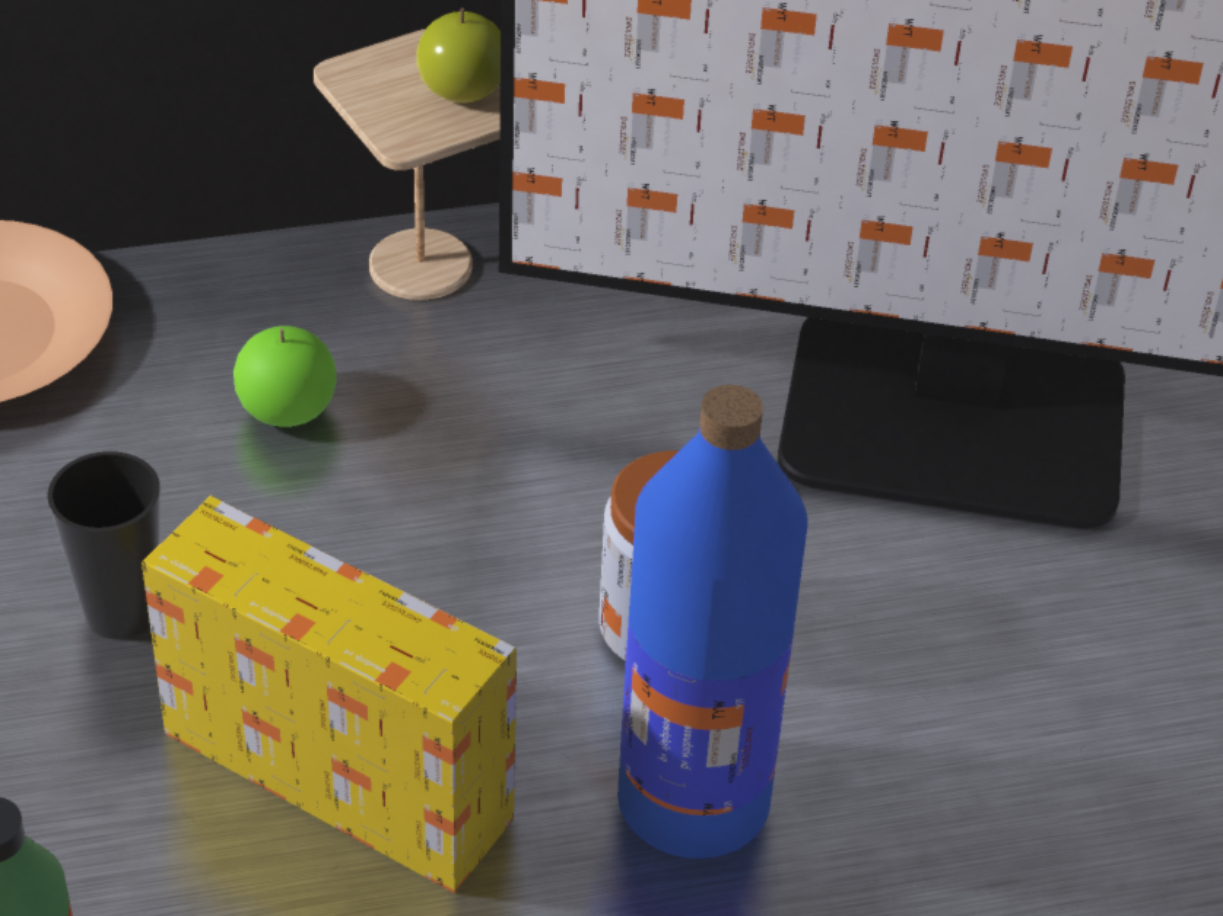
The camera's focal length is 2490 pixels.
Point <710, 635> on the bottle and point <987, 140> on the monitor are 0.4 meters apart.
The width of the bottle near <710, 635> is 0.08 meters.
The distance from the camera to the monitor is 1.41 meters.
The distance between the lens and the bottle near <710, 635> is 1.2 meters.
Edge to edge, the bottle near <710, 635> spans 0.08 meters.
